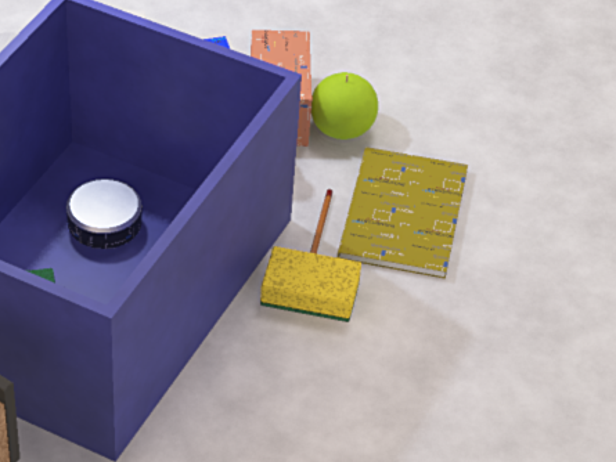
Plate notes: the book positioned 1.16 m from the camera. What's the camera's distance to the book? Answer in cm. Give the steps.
Depth = 116.0 cm (your figure)
Answer: 116.0 cm
